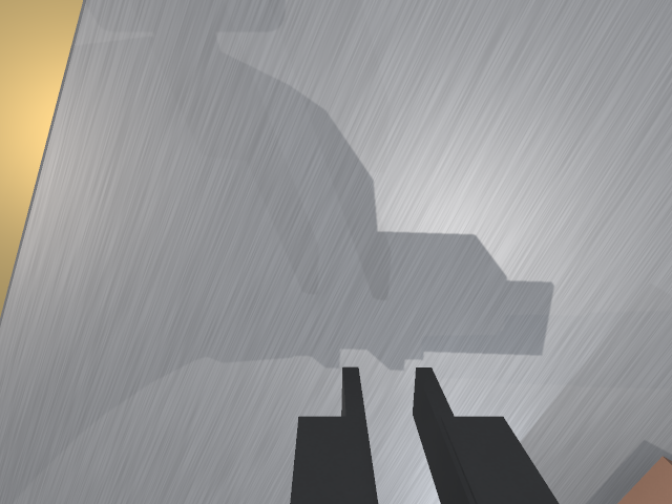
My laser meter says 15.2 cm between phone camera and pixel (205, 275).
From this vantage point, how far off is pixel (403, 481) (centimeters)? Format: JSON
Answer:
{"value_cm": 17.5}
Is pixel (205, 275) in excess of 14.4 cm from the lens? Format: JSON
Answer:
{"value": true}
